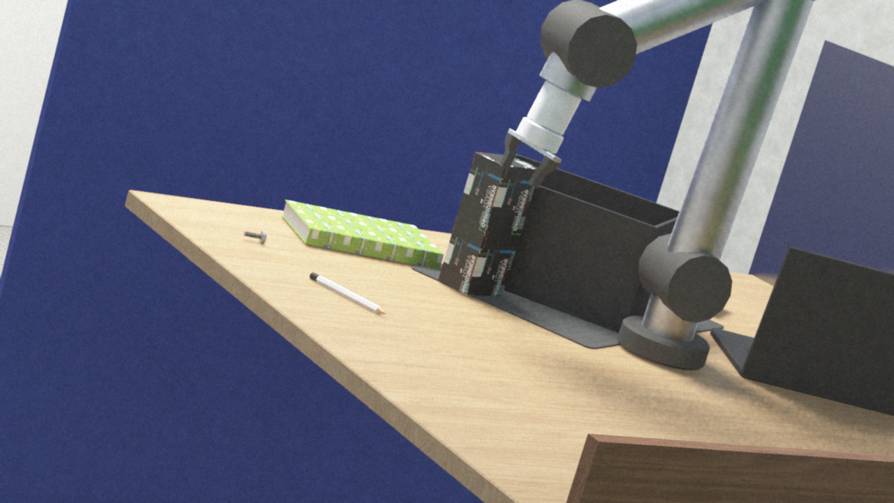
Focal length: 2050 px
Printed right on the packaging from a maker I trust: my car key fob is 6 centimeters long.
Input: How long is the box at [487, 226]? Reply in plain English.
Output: The longest visible dimension of the box at [487, 226] is 20 centimeters.
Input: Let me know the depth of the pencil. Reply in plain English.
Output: The range from the camera to the pencil is 282 centimeters.
